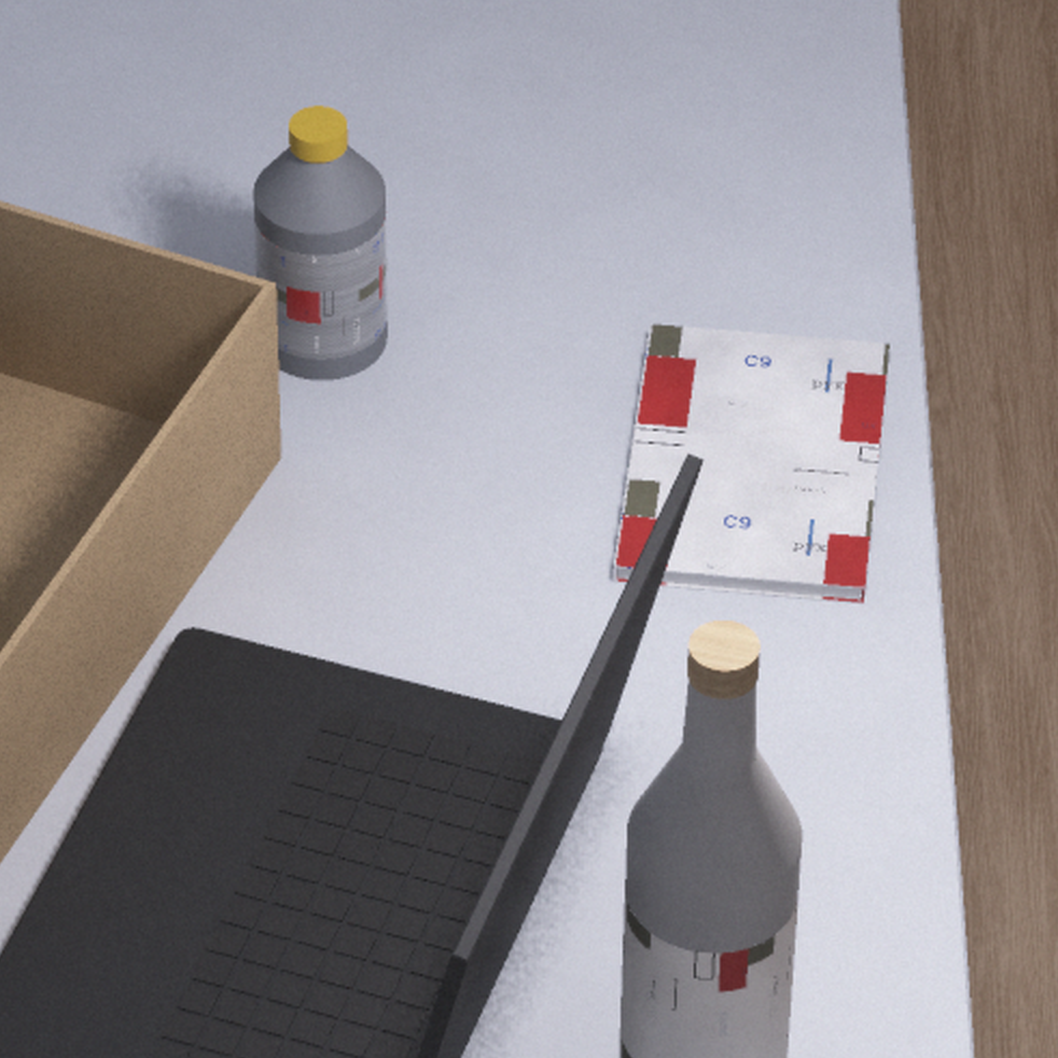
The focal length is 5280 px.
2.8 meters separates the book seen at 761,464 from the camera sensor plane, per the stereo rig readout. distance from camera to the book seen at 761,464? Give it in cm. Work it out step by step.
Depth = 280.0 cm (as stated)
There's nothing to calculate: the depth is 280.0 cm.
